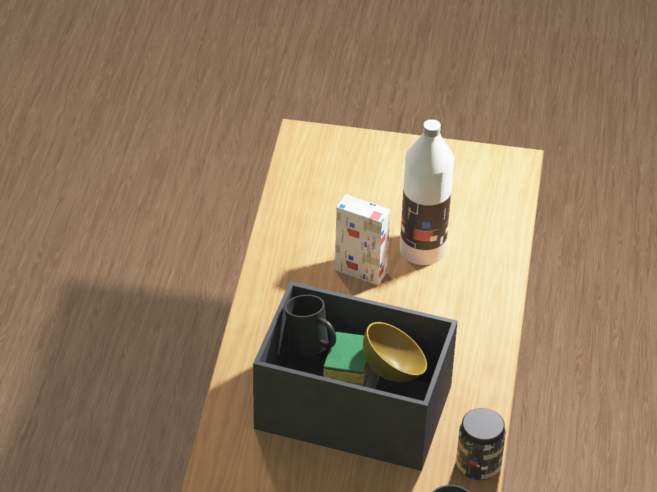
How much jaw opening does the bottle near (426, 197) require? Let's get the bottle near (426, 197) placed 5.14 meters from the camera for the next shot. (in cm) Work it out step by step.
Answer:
Distance from the camera ≈ 351.1 cm
Opposite edges: (403, 190), (450, 193)
Span in the image = √((450 − 403)² + (193 − 190)²) = 47 px
Focal length ≈ 1930 px
True span = distance from the camera × span in the image ÷ focal length = 351.1 × 47 ÷ 1930 = 8.6 cm
